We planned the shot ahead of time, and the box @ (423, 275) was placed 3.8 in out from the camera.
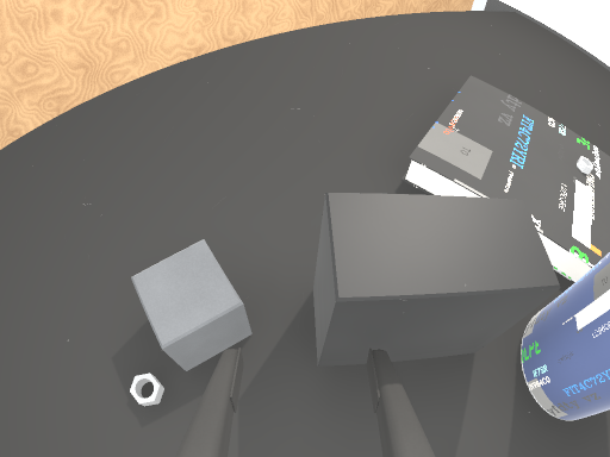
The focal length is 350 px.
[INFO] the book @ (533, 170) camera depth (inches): 8.2
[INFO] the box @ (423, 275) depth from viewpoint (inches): 3.8
